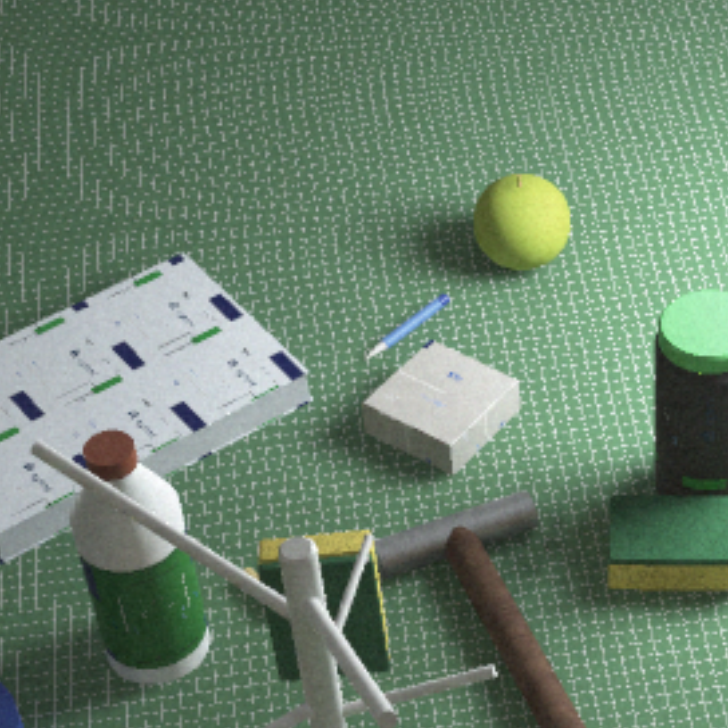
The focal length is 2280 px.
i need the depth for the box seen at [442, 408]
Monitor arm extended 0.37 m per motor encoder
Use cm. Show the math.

Real size ~ 8.4 cm
Endpoints: (389, 379), (494, 432)
Size in the image = sqrt((494 - 389)**2 + (432 - 379)**2) = 118 px
Distance = focal length * real size / size in the image = 2280 * 8.4 / 118 = 162.3 cm
